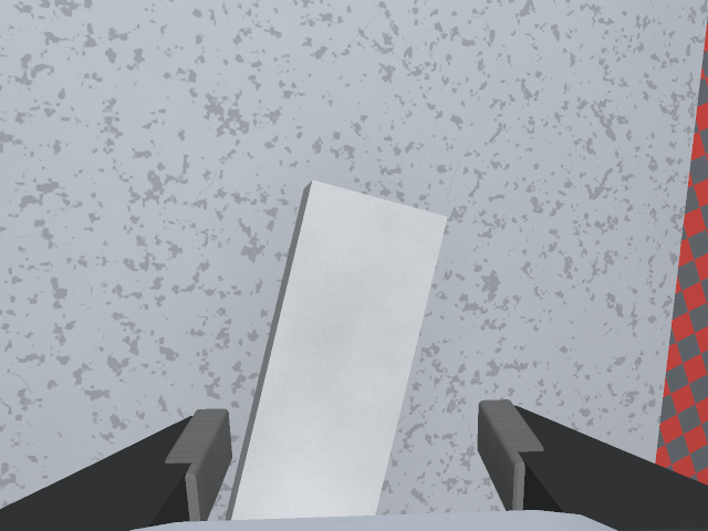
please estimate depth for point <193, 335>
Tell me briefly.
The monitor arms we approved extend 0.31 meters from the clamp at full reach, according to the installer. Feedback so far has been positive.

0.178 meters from the camera.

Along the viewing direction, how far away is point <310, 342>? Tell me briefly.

Roughly 0.156 meters.

